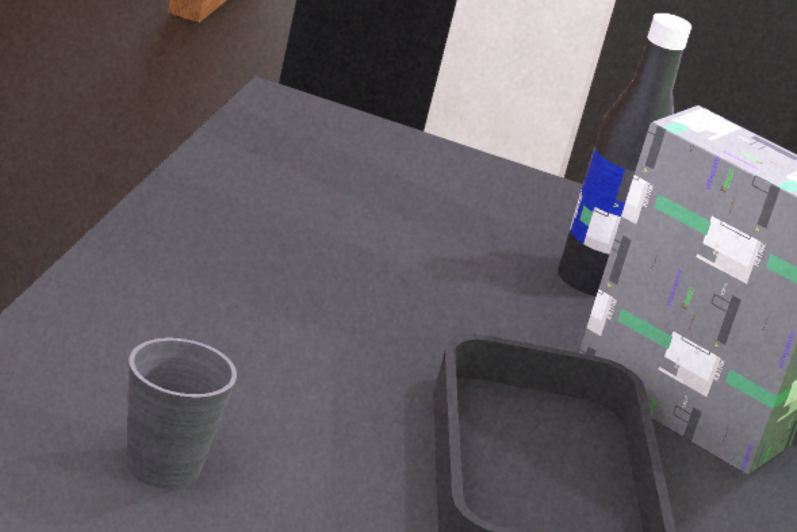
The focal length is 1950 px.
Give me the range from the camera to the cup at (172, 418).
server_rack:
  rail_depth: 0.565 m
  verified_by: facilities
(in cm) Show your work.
Actual size ≈ 5.7 cm
Endpoints: (127, 412), (222, 415)
Size in pixels = √((222 - 127)² + (415 - 412)²) = 95 px
Depth = focal length · actual size / size in pixels = 1950 · 5.7 / 95 = 117.0 cm
